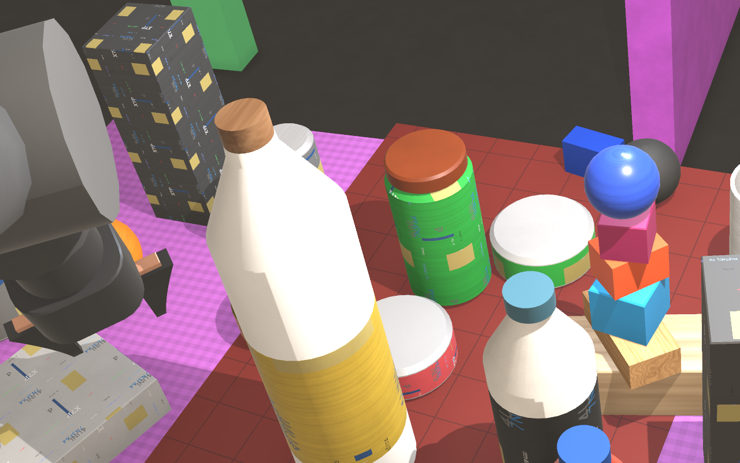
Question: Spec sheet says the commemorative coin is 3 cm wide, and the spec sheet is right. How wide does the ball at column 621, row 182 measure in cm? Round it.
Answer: 4 cm

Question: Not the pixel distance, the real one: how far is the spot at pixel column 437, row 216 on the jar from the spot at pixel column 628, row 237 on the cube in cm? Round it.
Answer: 18 cm

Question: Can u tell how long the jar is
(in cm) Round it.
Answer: 15 cm

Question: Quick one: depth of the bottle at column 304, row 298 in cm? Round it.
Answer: 65 cm

